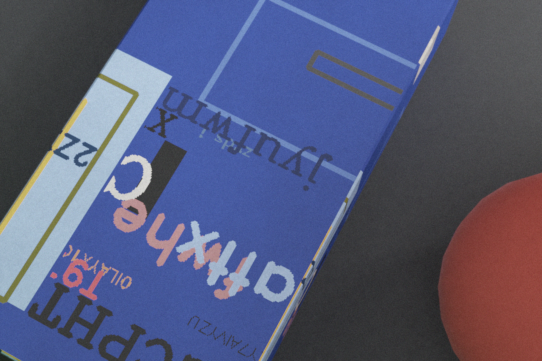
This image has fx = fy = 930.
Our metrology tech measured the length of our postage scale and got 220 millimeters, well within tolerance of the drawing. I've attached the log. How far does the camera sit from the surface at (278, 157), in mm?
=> Roughly 281 millimeters.
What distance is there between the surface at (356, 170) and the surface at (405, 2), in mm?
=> The distance is about 60 millimeters.
